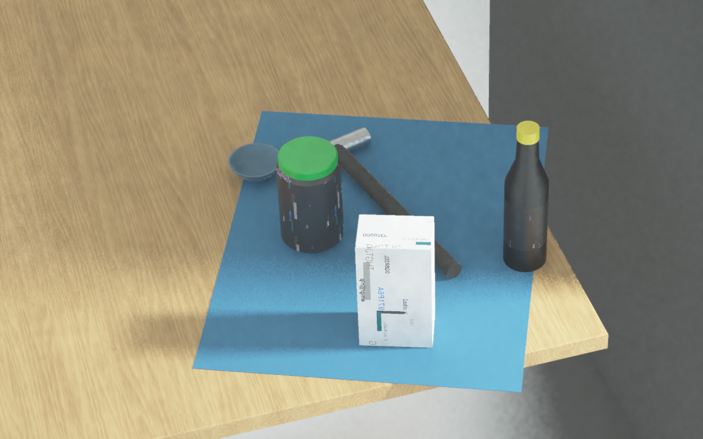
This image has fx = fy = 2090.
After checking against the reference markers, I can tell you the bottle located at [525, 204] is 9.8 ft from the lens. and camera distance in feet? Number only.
9.8
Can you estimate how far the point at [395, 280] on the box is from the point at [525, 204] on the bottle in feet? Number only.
0.8
